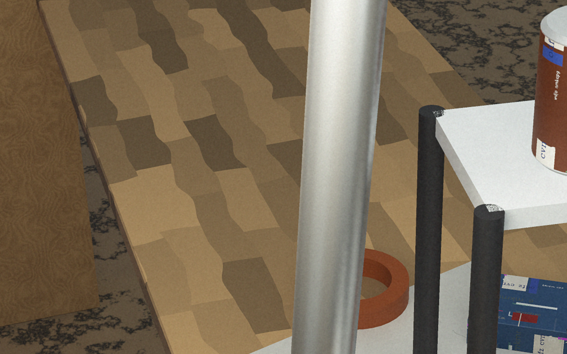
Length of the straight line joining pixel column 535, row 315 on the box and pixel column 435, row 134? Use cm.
Approximately 32.1 cm
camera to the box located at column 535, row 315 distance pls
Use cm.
Approximately 134.5 cm
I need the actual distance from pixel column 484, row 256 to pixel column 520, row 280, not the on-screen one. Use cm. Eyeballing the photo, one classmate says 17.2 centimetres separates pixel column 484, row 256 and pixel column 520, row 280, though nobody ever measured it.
Approximately 42.8 cm
